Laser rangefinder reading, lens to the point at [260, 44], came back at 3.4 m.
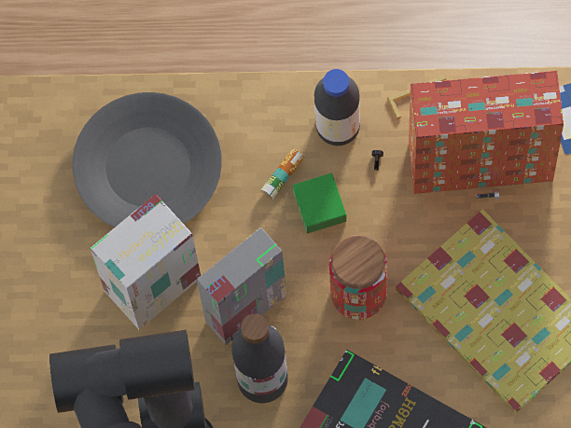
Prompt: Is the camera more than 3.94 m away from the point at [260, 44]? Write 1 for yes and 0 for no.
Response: 0

